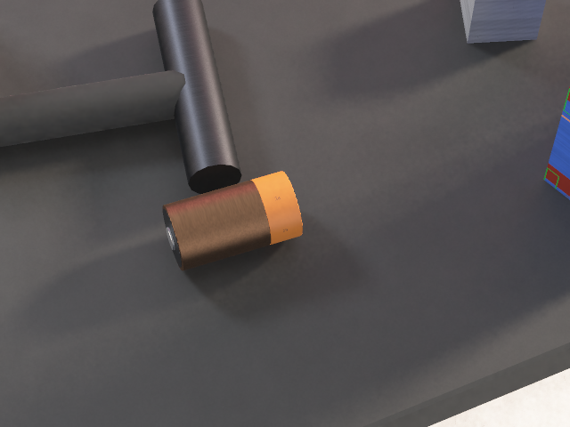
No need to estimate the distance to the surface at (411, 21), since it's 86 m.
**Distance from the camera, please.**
86 m can't be right. It looks like about 86.3 cm.

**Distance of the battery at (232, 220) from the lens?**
76.1 cm

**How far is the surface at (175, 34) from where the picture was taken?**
82.5 cm

